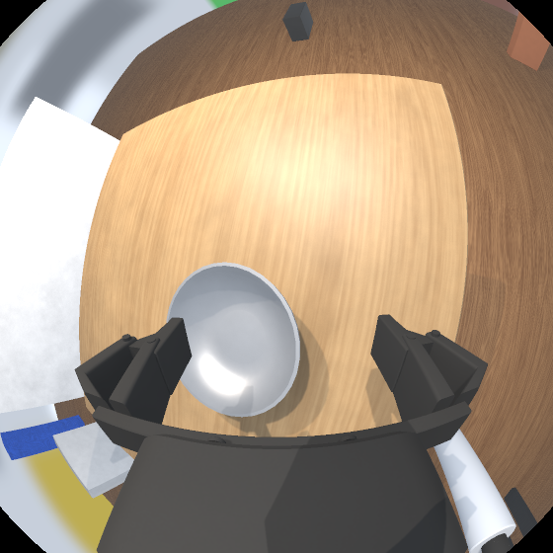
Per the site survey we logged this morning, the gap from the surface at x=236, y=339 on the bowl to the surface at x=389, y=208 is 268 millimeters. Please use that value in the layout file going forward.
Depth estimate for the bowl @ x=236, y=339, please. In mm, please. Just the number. 301
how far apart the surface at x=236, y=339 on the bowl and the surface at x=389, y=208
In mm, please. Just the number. 268
